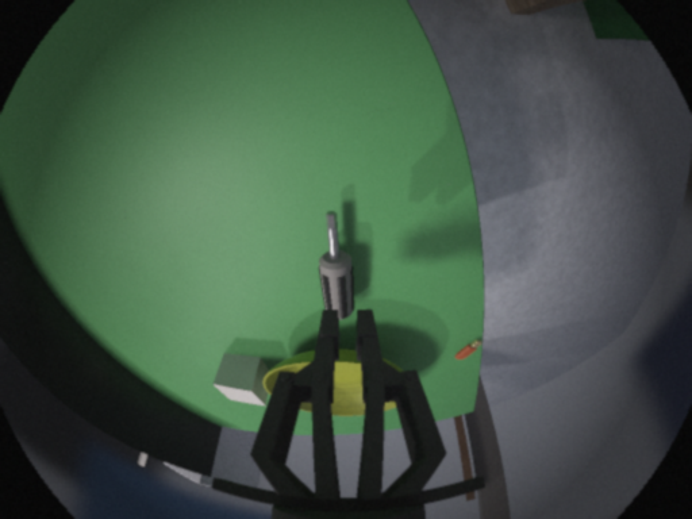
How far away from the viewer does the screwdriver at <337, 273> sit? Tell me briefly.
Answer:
16.1 cm, roughly.
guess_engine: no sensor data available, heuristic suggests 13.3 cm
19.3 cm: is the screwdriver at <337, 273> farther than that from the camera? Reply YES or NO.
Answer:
NO
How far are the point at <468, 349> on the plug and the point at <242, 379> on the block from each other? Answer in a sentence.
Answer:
The distance is about 29.4 cm.
